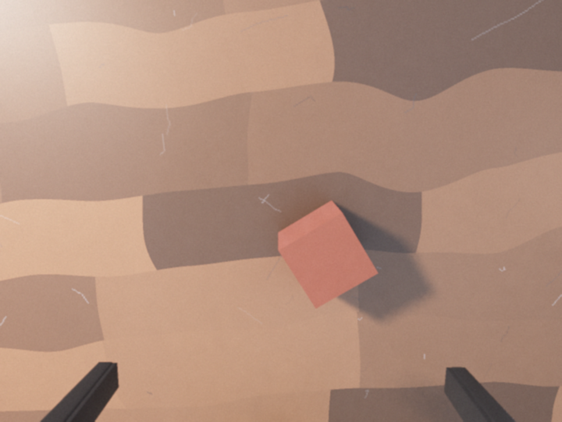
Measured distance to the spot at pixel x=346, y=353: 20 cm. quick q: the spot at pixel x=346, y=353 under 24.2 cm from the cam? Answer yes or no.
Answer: yes
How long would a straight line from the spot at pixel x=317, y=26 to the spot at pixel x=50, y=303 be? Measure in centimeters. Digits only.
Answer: 19.2
